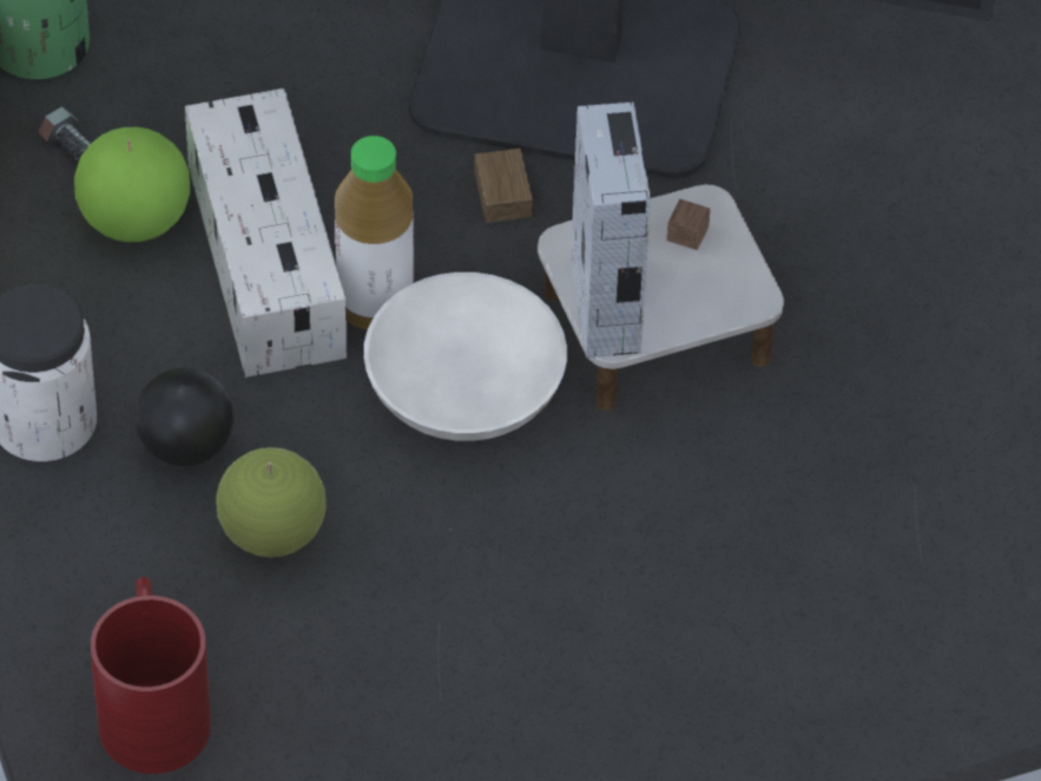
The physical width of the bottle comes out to 0.05 m.
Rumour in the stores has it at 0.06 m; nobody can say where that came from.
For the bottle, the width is 0.05 m.
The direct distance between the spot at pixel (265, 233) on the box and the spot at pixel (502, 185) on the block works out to 0.19 m.
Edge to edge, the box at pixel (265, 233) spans 0.08 m.
